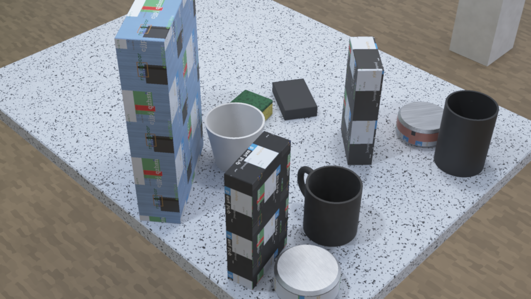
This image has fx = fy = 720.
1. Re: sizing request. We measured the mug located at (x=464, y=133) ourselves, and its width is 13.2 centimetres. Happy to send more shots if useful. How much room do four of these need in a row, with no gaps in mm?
528
